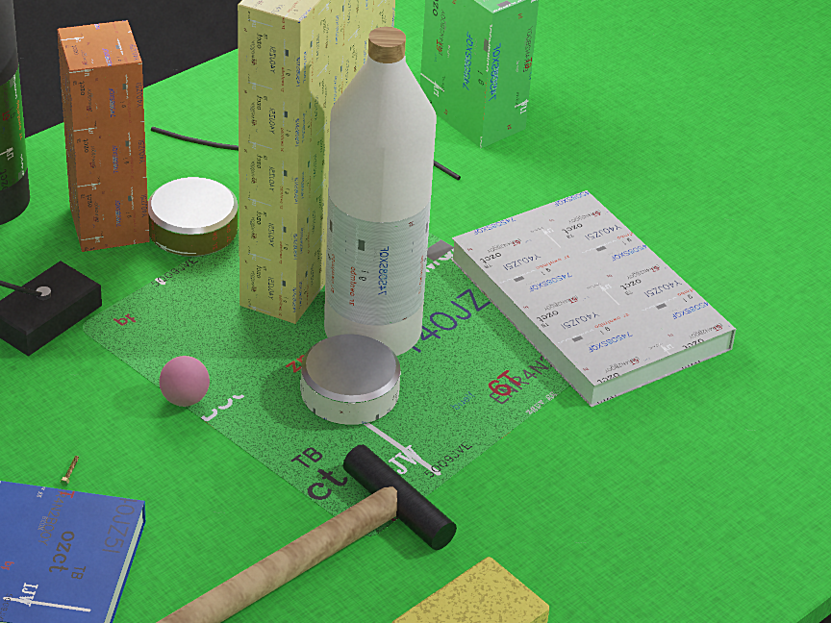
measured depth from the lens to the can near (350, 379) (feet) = 5
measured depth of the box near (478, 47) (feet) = 6
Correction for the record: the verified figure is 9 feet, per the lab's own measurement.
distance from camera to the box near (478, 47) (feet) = 9
